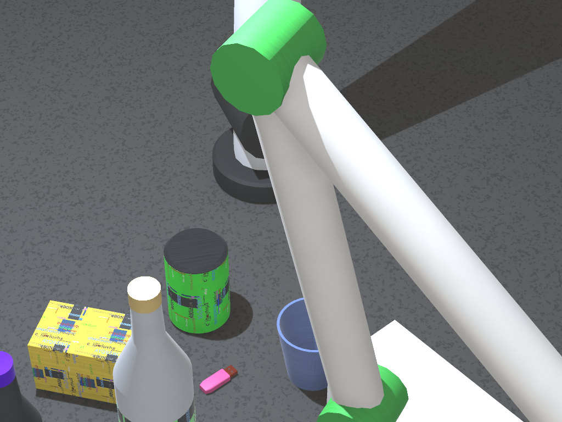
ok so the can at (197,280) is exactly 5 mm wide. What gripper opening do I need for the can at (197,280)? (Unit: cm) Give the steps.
5 mm can't be right, so I'll go by the picture.
Distance ≈ 143.2 cm
Opposite edges: (166, 282), (229, 279)
Span in pixels = sqrt((229 - 166)^2 + (282 - 279)^2) = 63 px
Focal length ≈ 1240 px
Actual span = distance * span in pixels / focal length = 143.2 * 63 / 1240 = 7.3 cm
